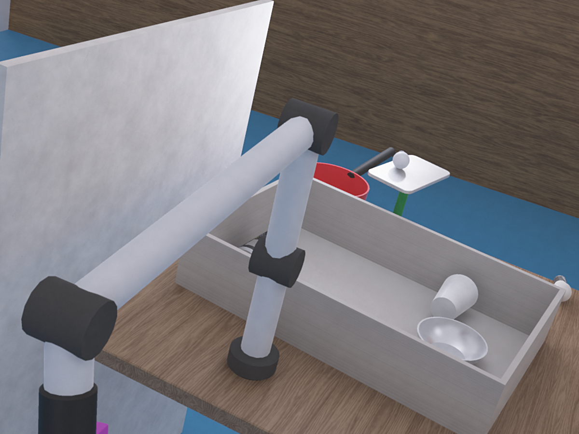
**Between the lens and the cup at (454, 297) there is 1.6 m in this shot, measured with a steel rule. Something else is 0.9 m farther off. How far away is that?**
It works out to 2.5 m.

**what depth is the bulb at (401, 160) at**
The z-distance from the camera to the bulb at (401, 160) is 1.8 m.

